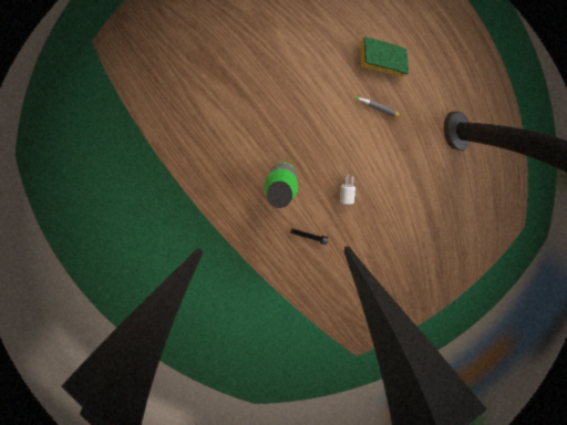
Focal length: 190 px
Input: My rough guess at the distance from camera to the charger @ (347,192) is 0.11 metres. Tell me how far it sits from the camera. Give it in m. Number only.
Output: 0.324
